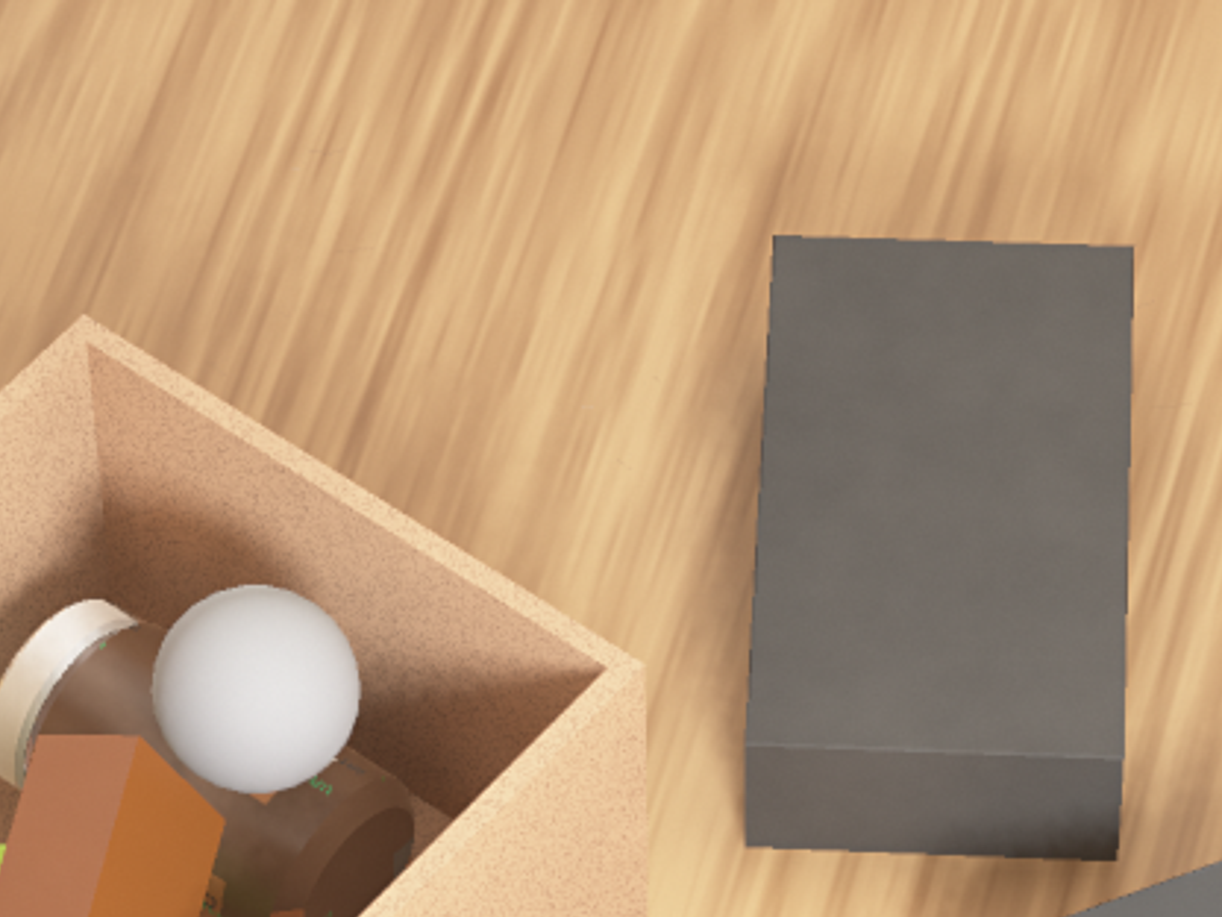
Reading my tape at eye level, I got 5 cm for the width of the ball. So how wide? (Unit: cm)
5 cm

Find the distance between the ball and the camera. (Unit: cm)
193 cm

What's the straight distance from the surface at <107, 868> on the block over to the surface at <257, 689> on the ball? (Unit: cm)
7 cm

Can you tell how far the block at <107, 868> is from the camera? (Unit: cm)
190 cm

